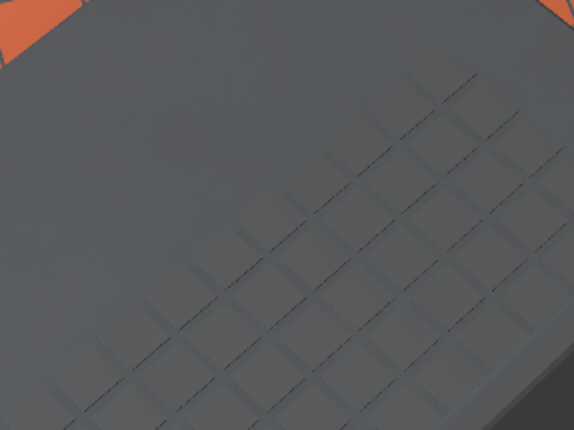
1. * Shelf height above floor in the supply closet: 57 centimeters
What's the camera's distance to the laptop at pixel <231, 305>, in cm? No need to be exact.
71 centimeters.
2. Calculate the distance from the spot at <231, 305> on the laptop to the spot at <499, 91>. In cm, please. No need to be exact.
11 centimeters.
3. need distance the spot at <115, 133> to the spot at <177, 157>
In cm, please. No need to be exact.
2 centimeters.
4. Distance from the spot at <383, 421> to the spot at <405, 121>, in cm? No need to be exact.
10 centimeters.
